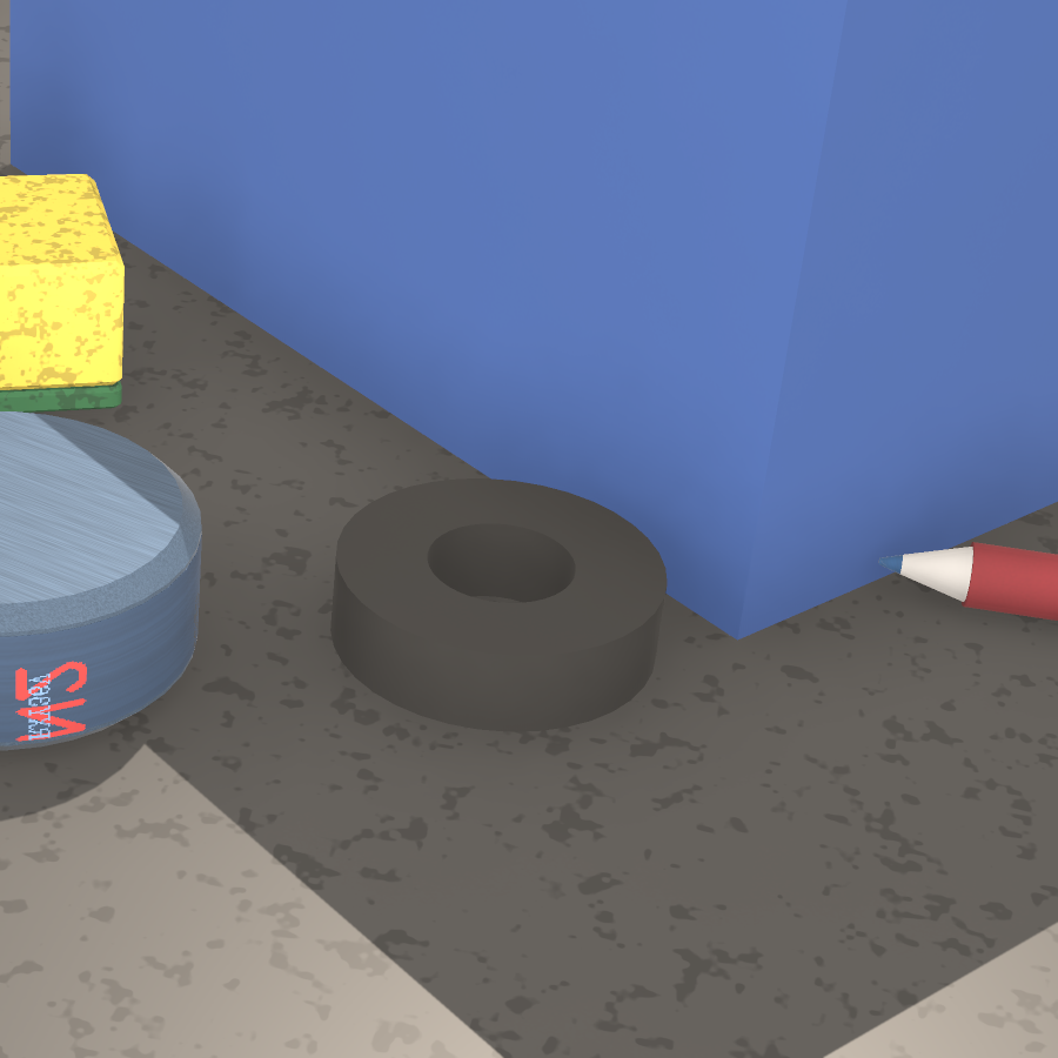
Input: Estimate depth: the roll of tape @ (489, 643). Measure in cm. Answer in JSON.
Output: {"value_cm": 52.6}
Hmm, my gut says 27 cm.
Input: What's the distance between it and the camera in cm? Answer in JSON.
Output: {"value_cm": 52.6}
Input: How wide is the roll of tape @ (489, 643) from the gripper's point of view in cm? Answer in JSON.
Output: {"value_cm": 6.9}
